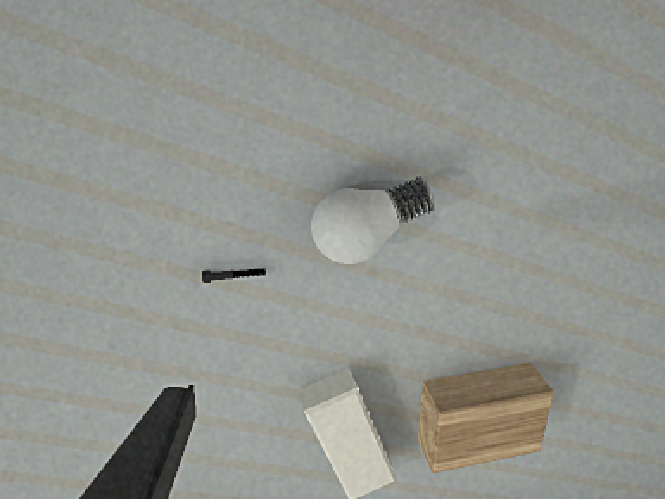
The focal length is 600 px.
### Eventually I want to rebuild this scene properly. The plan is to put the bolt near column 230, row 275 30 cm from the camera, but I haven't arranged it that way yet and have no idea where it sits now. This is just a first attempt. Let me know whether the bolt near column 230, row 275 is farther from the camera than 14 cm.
yes

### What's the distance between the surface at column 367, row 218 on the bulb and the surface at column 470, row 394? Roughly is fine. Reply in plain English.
~11 cm

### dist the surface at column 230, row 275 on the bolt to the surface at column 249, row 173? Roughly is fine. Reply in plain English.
My estimate is 4 cm.

